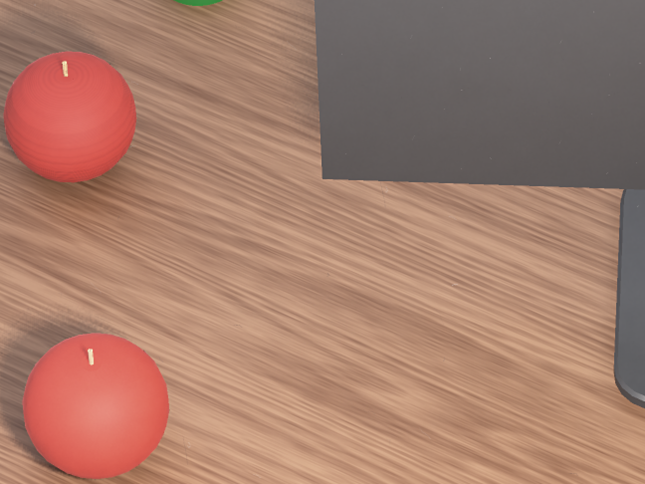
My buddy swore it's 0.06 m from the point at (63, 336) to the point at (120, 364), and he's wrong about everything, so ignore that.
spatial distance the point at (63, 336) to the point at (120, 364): 0.11 m
